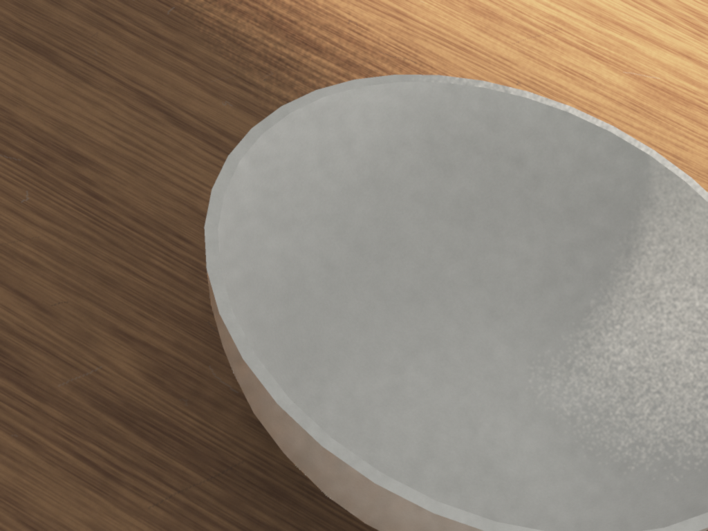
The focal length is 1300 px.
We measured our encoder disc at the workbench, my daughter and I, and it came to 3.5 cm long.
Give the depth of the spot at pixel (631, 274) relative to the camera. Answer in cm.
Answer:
35.1 cm.
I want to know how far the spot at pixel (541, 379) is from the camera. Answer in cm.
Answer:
Estimated at 34.7 cm.
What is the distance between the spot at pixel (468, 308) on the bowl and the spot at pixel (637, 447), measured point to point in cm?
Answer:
Roughly 6.1 cm in a straight line.
